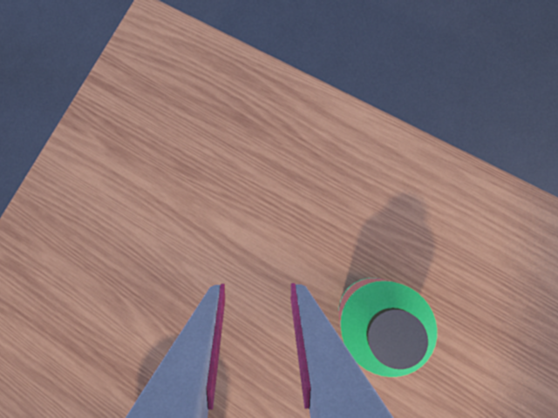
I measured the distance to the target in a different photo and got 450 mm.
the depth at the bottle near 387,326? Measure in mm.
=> 226 mm.
